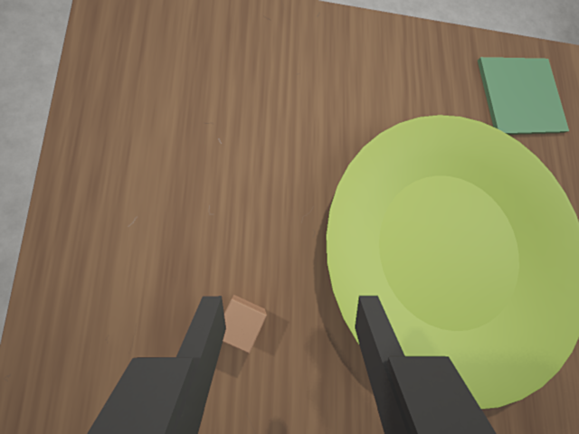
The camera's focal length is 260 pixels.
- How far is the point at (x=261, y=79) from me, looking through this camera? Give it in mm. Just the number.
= 223
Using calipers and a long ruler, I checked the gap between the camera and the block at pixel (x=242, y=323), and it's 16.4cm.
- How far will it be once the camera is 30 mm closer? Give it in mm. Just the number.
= 134
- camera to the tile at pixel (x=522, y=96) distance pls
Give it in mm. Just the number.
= 255
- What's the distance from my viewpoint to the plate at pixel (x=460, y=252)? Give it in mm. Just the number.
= 217
